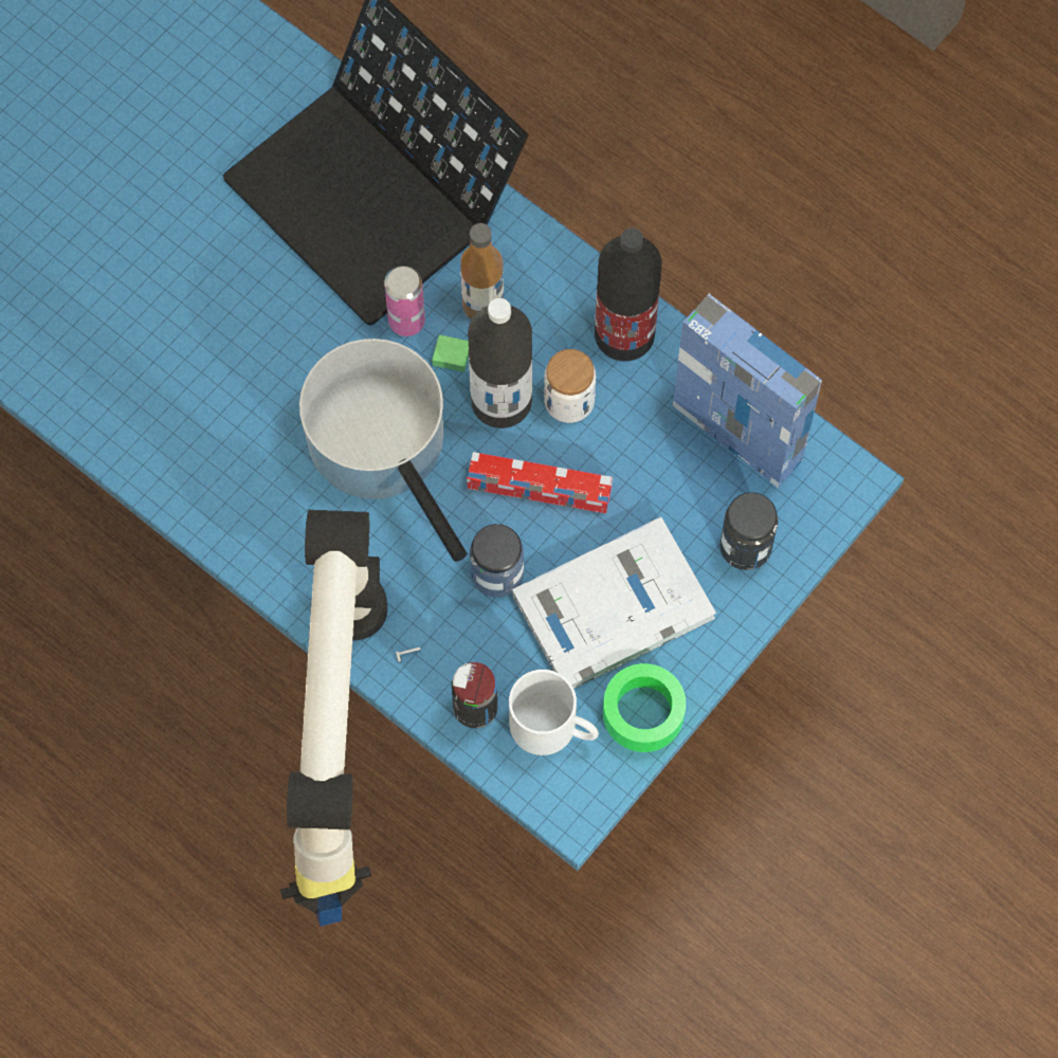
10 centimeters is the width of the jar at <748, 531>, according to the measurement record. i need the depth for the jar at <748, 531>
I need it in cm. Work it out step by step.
Real size ≈ 10.0 cm (from the question)
Edge pixels: (722, 525), (775, 537)
Size in the image = √((775 − 722)² + (537 − 525)²) = 54 px
Focal length ≈ 2860 px
Distance from the camera = focal length × real size ÷ size in the image = 2860 × 10.0 ÷ 54 = 529.6 cm
